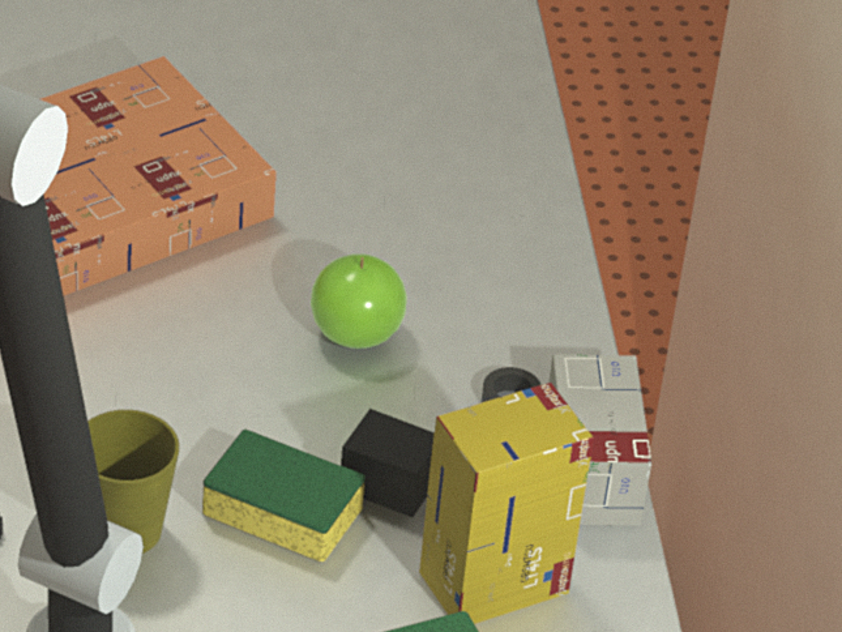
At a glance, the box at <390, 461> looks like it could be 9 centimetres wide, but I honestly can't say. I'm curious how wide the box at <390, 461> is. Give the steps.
Depth ≈ 247.2 cm
Endpoints: (344, 445), (428, 477)
Size in the image = √((428 − 344)² + (477 − 445)²) = 90 px
Focal length ≈ 3120 px
Actual size = depth × size in the image / focal length = 247.2 × 90 / 3120 = 7.1 cm
